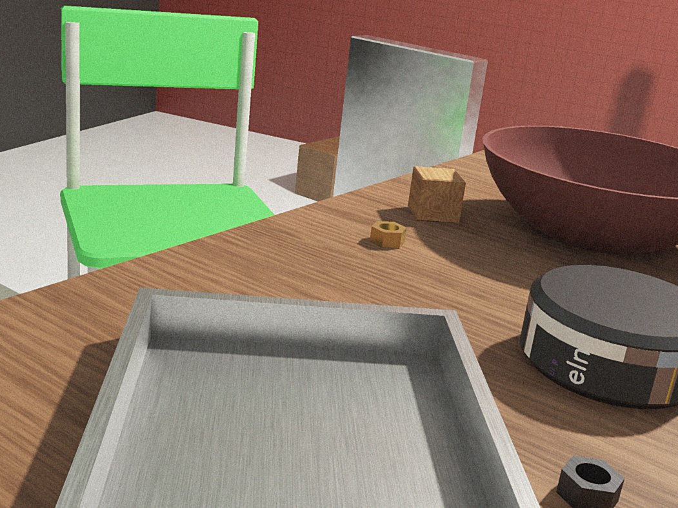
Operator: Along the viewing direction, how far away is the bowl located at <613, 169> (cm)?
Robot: 63.9
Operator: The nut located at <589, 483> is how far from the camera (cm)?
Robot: 29.6
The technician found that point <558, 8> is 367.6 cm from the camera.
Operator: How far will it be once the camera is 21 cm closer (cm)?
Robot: 346.6
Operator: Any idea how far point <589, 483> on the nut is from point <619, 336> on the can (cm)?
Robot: 8.1
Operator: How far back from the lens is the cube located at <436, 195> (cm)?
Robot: 56.6
